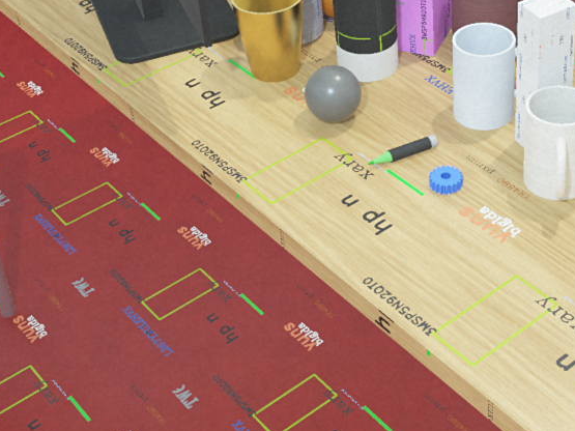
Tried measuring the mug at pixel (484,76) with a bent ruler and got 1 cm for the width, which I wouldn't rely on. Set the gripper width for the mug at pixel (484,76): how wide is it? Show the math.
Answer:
Depth: about 132.8 cm
Endpoints: (453, 76), (514, 76)
Size in pixels = 514 - 453 = 61 px
Focal length: about 1180 px
Actual size = depth * size in pixels / focal length = 132.8 * 61 / 1180 = 6.9 cm
